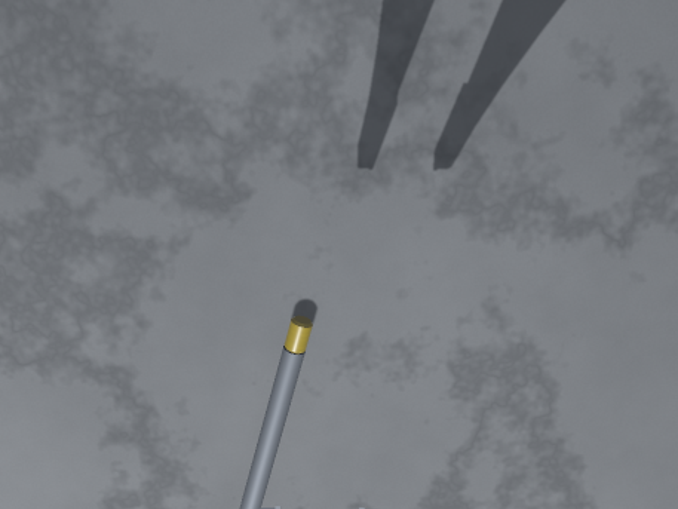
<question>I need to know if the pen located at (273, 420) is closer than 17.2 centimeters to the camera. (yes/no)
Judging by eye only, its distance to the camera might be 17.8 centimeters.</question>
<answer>no</answer>
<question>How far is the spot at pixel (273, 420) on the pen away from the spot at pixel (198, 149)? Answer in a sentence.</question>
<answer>Going straight from the spot at pixel (273, 420) on the pen to the spot at pixel (198, 149) covers 11 centimeters.</answer>
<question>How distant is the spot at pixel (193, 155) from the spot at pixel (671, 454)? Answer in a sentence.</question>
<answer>The vector from the spot at pixel (671, 454) to the spot at pixel (193, 155) has a length of 23.5 centimeters.</answer>
